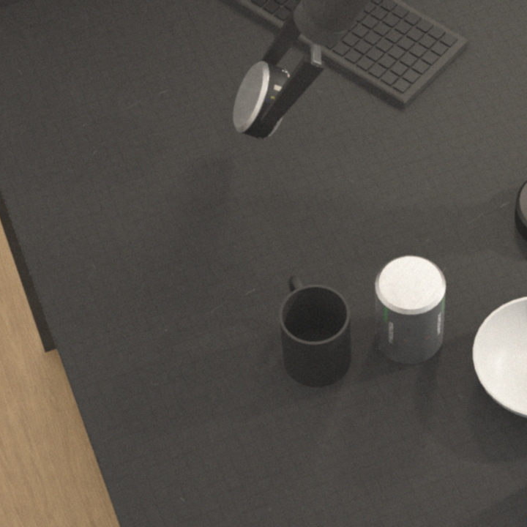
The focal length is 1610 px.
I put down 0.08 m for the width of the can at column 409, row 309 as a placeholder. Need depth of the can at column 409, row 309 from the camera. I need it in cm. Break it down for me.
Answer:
Physical size: about 7.2 cm
Edge pixels: (375, 309), (443, 309)
Size in pixels = 443 - 375 = 68 px
Distance = focal length * physical size / size in pixels = 1610 * 7.2 / 68 = 170.5 cm
